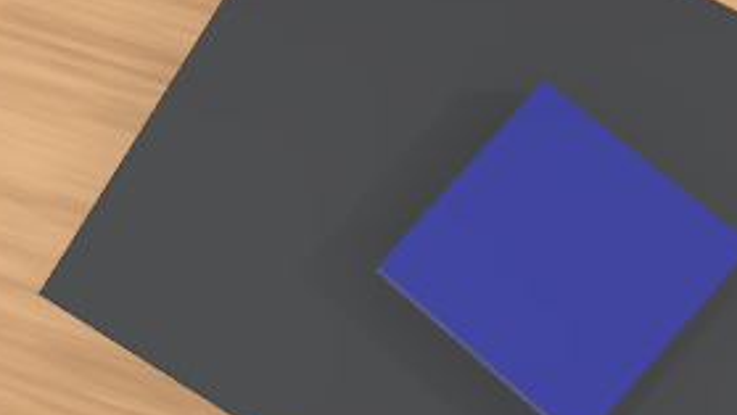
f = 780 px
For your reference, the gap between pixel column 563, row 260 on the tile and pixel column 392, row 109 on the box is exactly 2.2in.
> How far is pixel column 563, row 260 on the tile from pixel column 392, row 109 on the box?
2.2in
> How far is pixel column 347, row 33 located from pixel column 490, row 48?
1.4in
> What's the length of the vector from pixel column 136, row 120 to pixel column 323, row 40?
2.7in
